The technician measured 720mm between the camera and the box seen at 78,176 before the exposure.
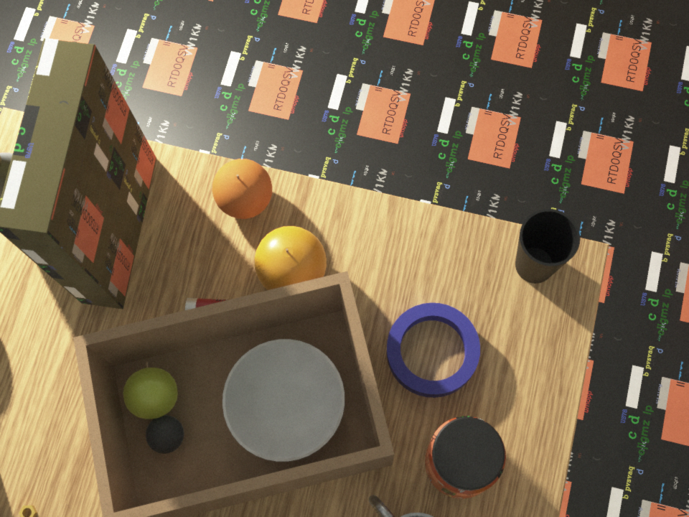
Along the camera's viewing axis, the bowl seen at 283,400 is 846mm out.
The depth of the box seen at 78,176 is 720mm.
